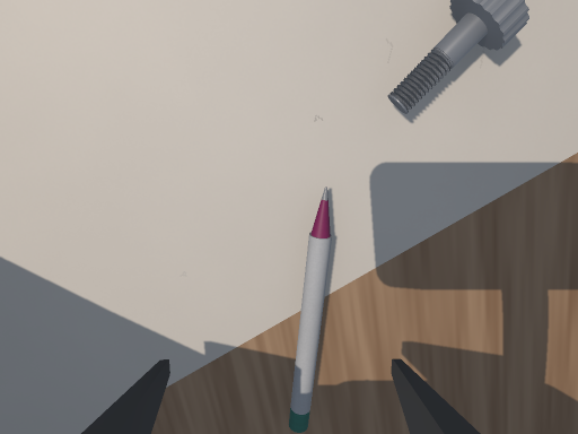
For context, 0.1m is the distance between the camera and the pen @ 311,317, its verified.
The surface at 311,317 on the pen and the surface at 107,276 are 0.054m apart.
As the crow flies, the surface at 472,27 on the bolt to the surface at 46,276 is 0.115m.
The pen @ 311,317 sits 0.1m from the camera.
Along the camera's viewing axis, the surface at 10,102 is 0.09m out.
